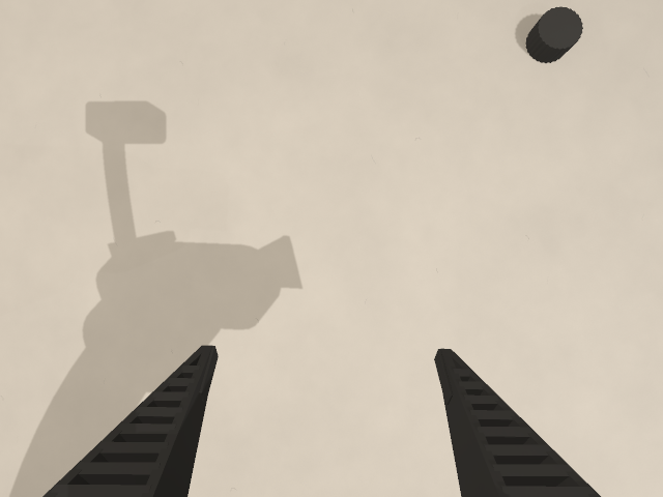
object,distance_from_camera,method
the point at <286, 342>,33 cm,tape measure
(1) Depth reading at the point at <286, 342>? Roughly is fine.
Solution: 33 cm
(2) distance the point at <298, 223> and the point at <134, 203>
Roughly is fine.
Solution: 16 cm
